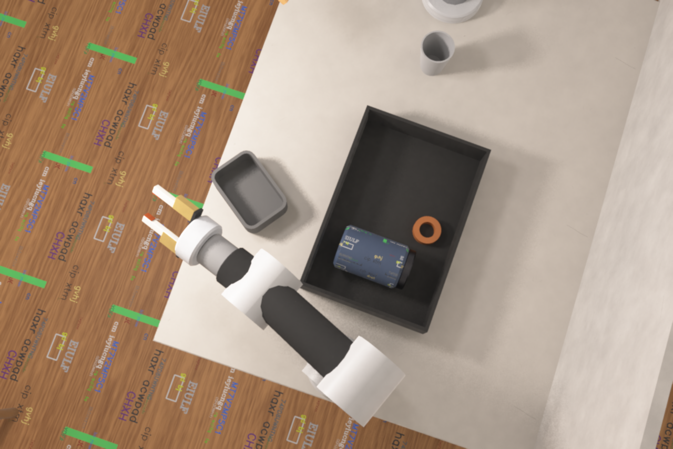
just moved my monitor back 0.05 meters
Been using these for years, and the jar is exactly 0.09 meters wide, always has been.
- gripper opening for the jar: 0.09 meters
